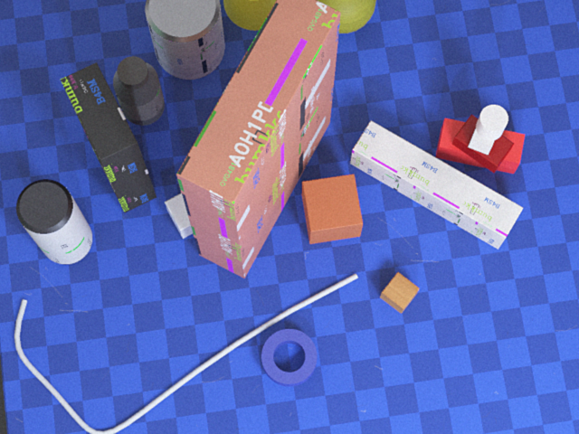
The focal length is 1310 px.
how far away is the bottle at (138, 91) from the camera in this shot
1297 millimeters
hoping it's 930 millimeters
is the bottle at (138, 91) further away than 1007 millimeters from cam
Yes
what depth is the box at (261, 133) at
1071 millimeters
